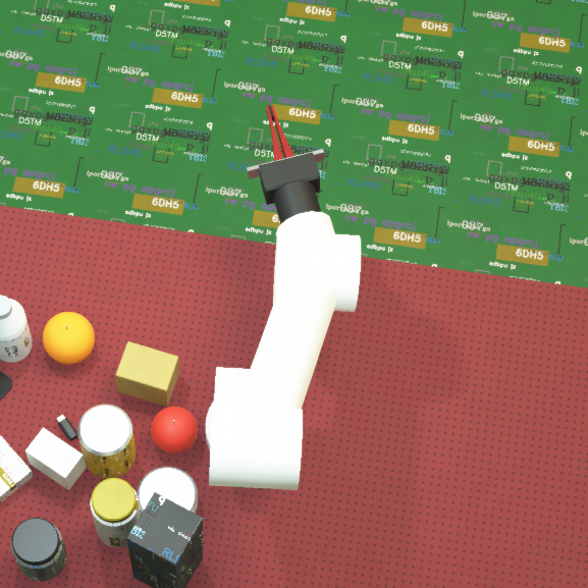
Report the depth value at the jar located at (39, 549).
1.95m

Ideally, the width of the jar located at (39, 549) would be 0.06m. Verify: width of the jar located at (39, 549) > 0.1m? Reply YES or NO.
NO

